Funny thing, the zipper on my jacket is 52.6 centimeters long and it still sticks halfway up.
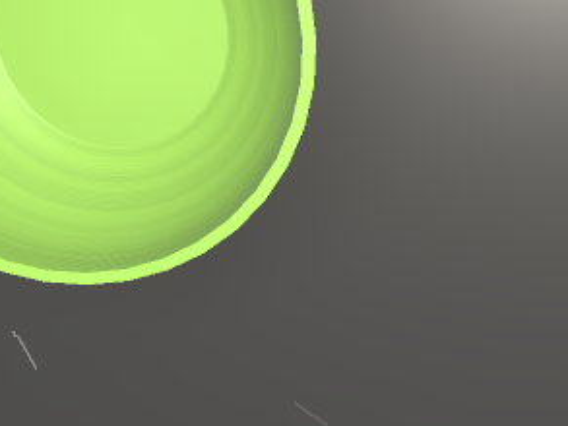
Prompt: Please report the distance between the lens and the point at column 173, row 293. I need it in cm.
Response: 23.3

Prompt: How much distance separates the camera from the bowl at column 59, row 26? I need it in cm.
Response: 21

